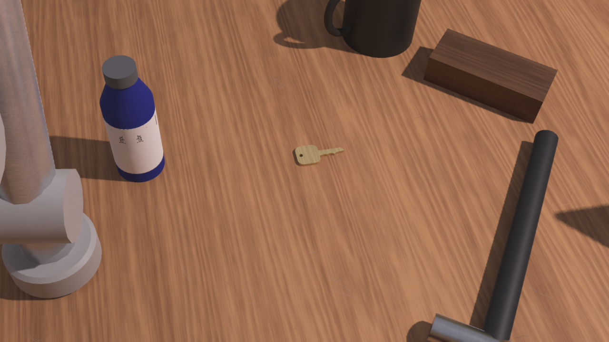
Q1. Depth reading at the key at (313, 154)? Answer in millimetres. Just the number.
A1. 744

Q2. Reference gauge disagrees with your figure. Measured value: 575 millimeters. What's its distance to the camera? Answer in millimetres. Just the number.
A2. 575

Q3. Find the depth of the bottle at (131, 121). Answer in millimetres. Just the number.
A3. 496

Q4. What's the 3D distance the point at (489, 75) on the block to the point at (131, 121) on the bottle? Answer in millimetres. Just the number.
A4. 310

